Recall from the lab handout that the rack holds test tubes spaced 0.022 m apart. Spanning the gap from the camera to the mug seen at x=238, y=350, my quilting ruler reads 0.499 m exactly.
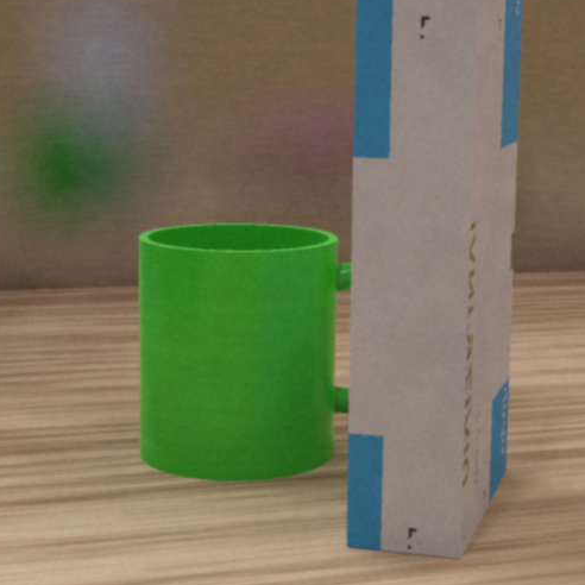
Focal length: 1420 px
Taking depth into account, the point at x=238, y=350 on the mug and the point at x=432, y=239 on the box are 0.107 m apart.
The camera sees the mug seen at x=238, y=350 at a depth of 0.499 m.
